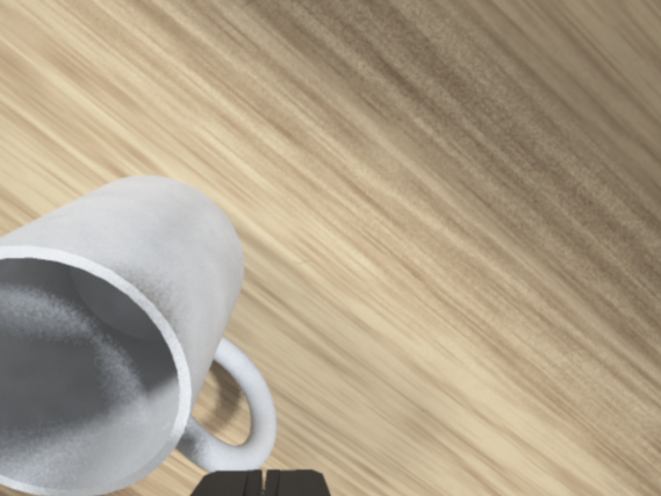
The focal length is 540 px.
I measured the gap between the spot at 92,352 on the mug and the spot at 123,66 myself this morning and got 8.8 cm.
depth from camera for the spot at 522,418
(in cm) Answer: 19.8 cm
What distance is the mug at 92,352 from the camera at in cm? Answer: 16.7 cm
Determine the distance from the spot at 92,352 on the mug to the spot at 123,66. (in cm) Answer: 8.8 cm
